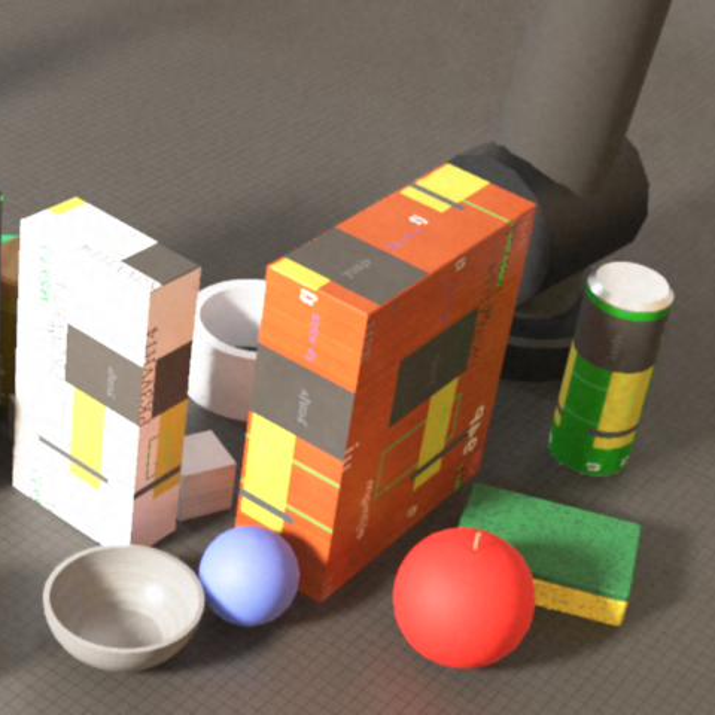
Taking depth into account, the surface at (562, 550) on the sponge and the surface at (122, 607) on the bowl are 25.2 centimetres apart.
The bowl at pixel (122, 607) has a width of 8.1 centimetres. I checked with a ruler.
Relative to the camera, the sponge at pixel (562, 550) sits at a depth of 100.4 centimetres.
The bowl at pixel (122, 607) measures 8.1 centimetres across.
